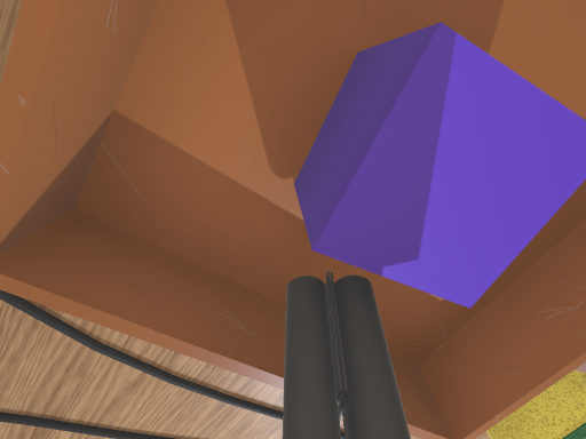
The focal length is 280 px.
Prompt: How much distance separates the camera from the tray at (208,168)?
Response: 11.5 centimeters

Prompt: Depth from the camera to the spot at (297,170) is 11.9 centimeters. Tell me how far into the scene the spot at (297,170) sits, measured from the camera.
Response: 11.9 centimeters

